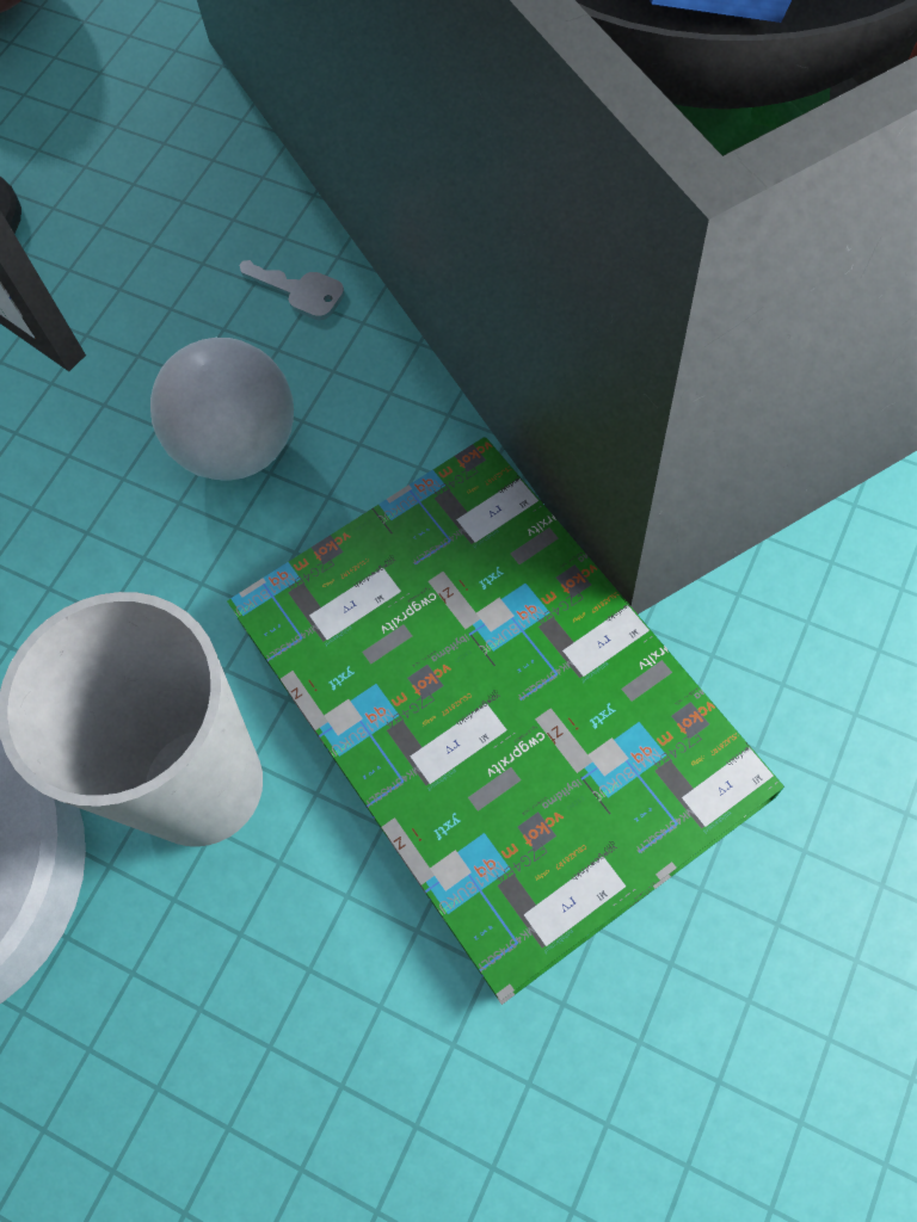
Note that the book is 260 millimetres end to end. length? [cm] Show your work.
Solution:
Physical size ≈ 26.0 cm (as stated)
So the length is 26.0 cm.
